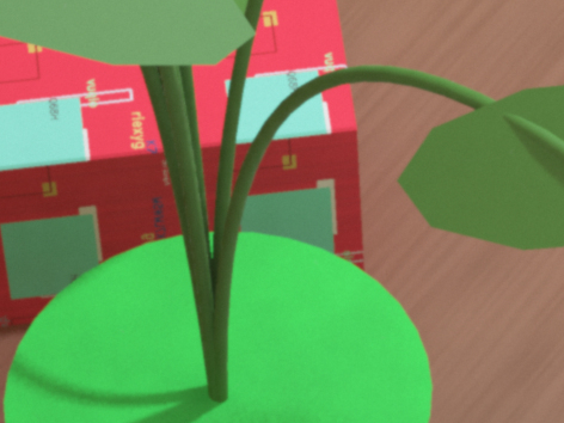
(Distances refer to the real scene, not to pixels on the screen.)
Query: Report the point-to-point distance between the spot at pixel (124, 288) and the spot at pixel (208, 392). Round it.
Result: Roughly 5 cm.
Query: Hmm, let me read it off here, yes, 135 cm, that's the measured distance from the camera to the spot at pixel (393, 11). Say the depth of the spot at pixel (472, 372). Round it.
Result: The camera is 125 cm from the spot at pixel (472, 372).
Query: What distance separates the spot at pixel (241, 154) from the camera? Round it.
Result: 123 cm.
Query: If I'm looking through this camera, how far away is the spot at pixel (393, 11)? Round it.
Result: 135 cm.
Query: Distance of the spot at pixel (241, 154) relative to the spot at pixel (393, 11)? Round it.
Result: It comes to 14 cm.
